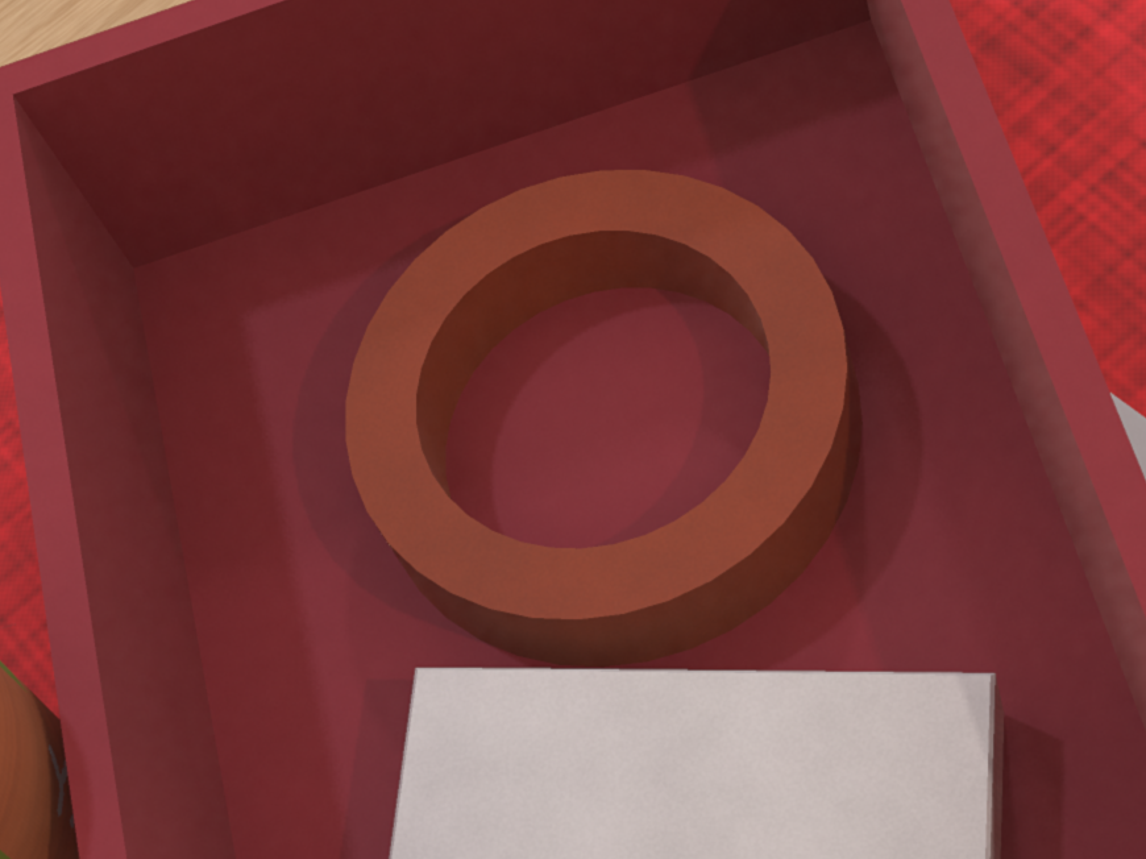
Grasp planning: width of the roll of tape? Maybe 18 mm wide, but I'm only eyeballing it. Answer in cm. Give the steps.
Distance from the camera ≈ 55.0 cm
Edge pixels: (361, 495), (846, 343)
Size in pixels = sqrt((846 - 361)^2 + (495 - 343)^2) = 508 px
Focal length ≈ 2650 px
Physical size = distance from the camera * size in pixels / focal length = 55.0 * 508 / 2650 = 10.5 cm
